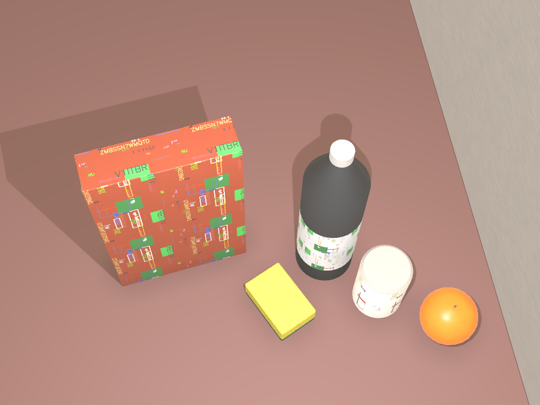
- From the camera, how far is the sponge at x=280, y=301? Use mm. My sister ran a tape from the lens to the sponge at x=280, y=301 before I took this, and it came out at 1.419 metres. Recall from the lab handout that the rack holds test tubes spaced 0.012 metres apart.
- 1419 millimeters
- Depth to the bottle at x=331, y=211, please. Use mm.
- approximately 1224 millimeters
